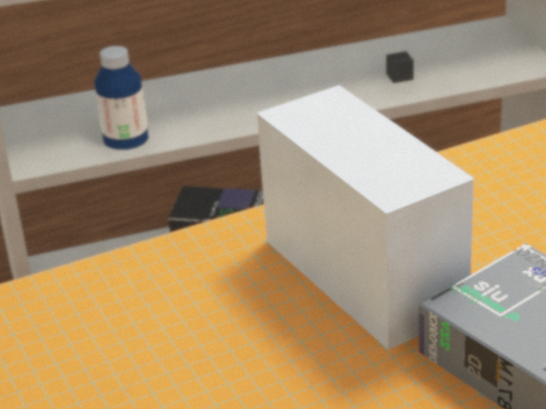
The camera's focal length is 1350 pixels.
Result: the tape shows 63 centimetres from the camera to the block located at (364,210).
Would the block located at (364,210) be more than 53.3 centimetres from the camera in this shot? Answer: yep
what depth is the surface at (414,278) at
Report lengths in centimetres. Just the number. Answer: 64.2
